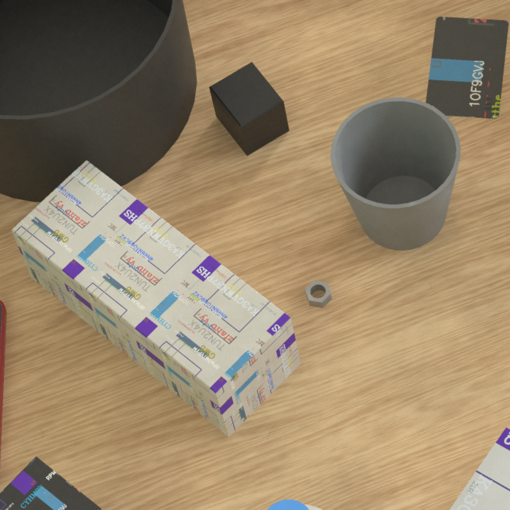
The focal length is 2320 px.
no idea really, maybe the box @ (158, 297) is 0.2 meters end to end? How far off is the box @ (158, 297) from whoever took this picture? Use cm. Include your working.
Real size ≈ 20.4 cm
Edge pixels: (41, 201), (275, 389)
Size in the image = √((275 - 41)² + (389 - 201)²) = 300 px
Depth = focal length · real size / size in the image = 2320 · 20.4 / 300 = 157.8 cm
